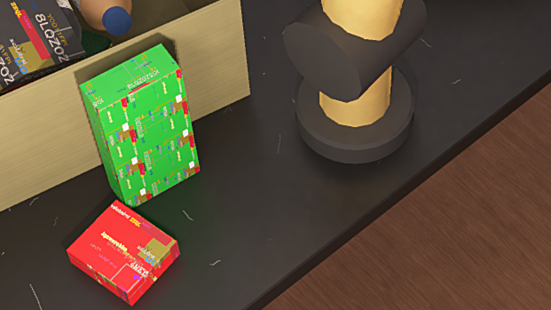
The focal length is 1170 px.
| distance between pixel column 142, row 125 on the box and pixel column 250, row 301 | 21 centimetres |
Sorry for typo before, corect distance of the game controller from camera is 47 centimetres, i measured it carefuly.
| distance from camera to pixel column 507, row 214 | 199 centimetres |
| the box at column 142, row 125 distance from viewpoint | 118 centimetres |
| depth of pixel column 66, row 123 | 122 centimetres |
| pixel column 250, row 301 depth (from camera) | 121 centimetres |
